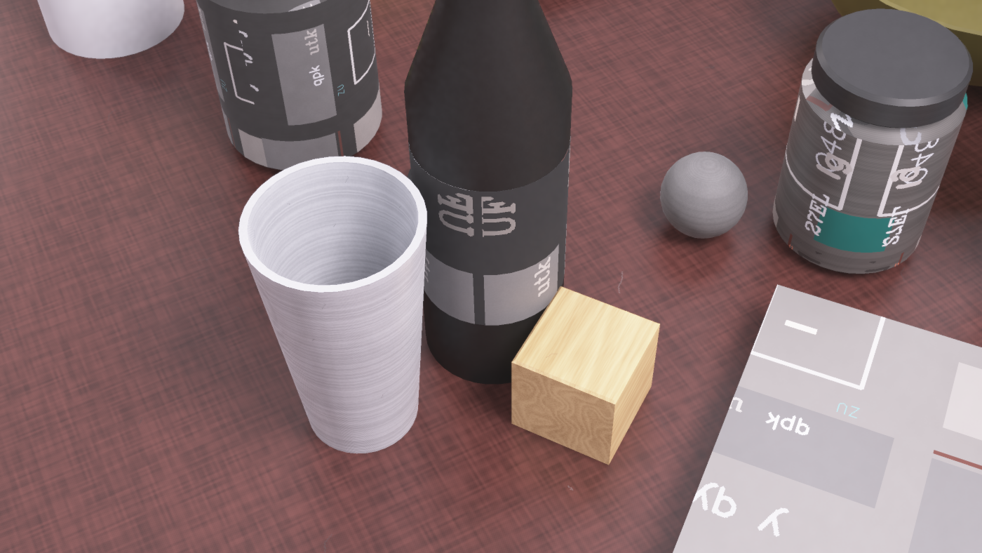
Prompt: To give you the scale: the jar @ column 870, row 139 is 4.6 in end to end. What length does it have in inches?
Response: 4.6

